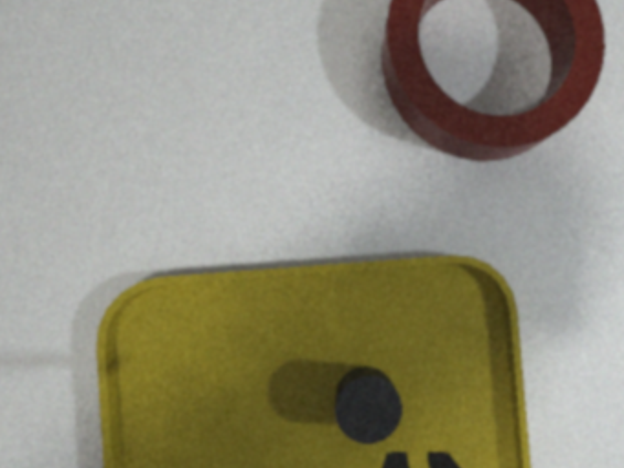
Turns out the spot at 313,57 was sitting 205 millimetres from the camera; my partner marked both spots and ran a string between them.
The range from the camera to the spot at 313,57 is 205 millimetres.
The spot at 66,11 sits 214 millimetres from the camera.
